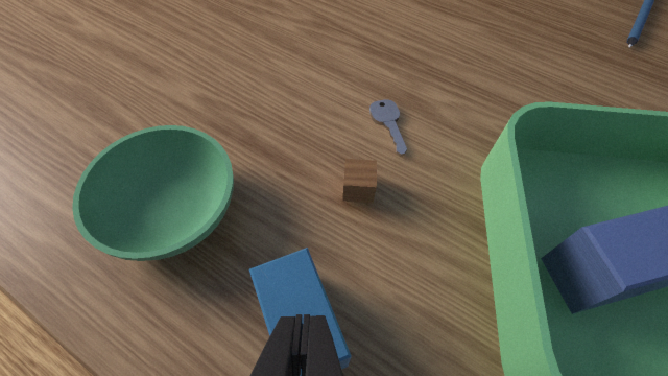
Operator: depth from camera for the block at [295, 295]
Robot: 16.8 cm
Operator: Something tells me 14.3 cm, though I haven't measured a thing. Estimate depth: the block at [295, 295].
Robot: 16.8 cm
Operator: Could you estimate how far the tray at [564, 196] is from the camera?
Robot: 23.3 cm
